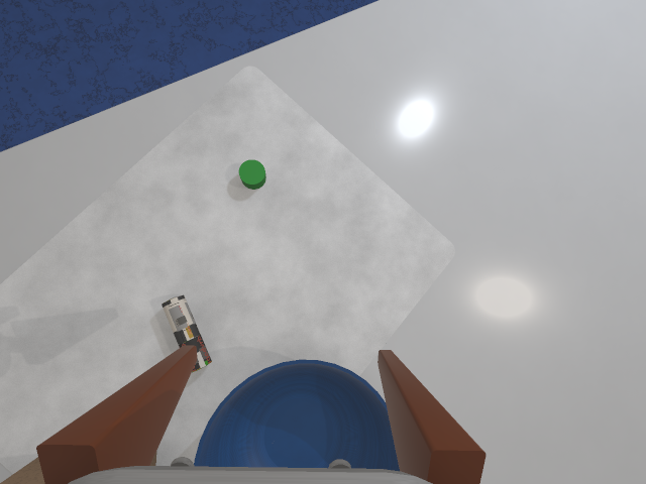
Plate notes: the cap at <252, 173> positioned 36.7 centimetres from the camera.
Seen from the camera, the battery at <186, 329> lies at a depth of 33.2 centimetres.
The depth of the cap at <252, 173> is 36.7 centimetres.
